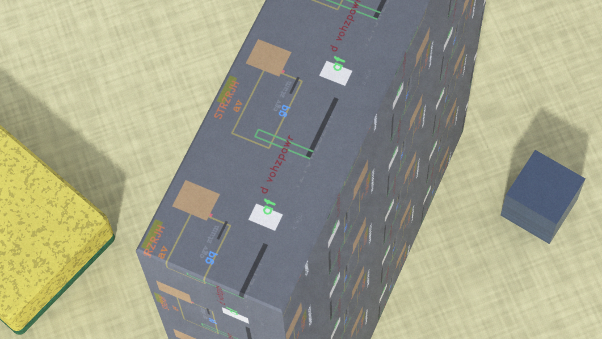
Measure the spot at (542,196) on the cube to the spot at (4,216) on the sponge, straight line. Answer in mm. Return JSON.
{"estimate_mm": 276}
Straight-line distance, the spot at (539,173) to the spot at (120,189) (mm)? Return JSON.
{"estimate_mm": 224}
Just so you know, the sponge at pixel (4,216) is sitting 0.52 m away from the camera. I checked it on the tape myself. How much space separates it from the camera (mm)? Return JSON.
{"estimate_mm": 520}
